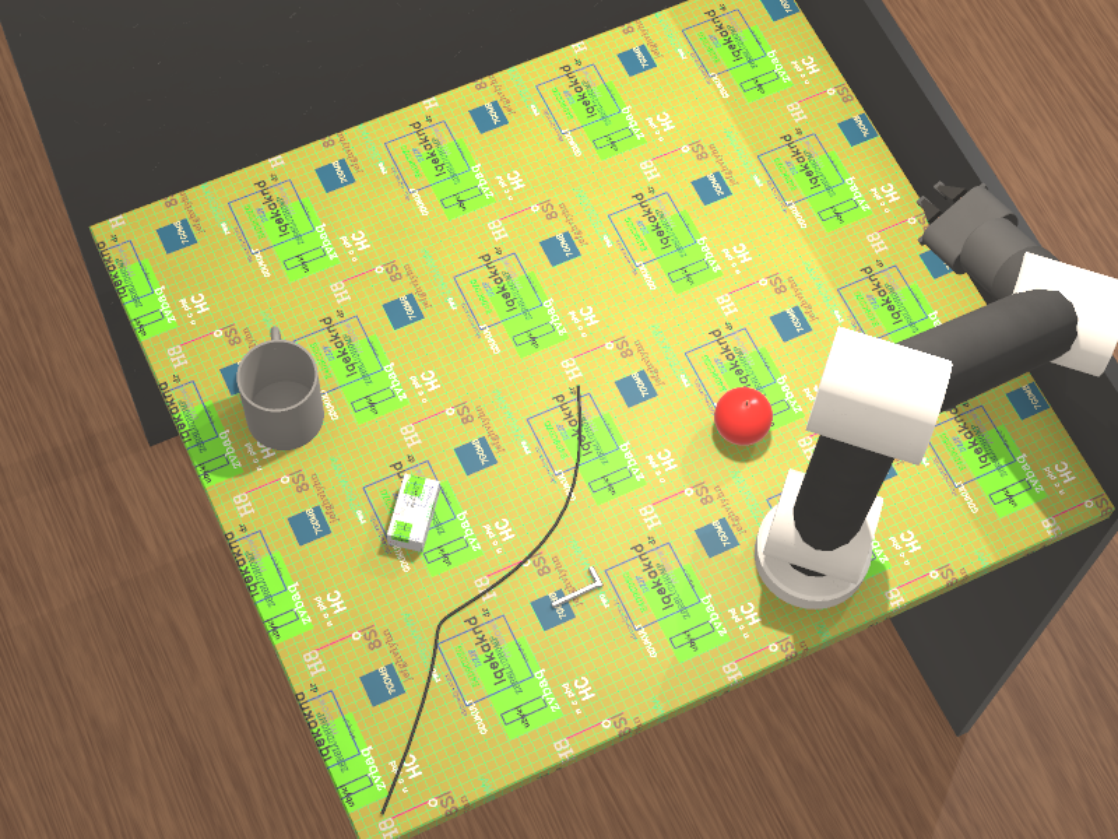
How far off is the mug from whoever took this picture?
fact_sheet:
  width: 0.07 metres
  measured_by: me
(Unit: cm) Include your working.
Real size ≈ 7.0 cm (from the question)
Edges: (240, 397), (318, 379)
Size in pixels = √((318 − 240)² + (397 − 379)²) = 80 px
Focal length ≈ 2070 px
Distance from the camera = focal length × real size ÷ size in pixels = 2070 × 7.0 ÷ 80 = 181.1 cm
